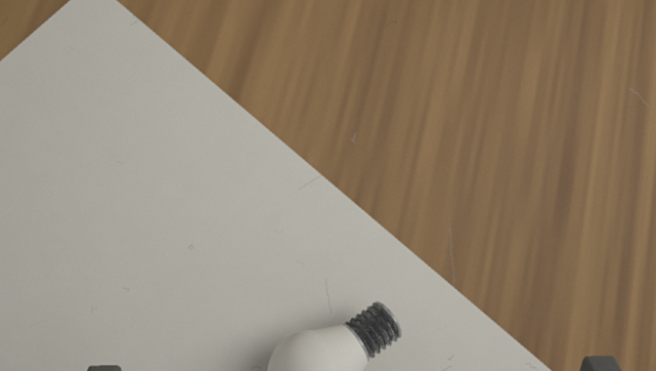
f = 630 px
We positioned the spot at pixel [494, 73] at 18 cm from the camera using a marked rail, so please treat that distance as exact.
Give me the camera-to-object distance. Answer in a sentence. That's given as 18 cm.
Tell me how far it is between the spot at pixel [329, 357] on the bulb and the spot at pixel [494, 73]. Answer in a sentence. It comes to 9.5 cm.
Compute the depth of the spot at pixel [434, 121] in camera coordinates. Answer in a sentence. It's 17.2 cm away.
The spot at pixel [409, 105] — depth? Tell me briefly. 17.1 cm from the camera.
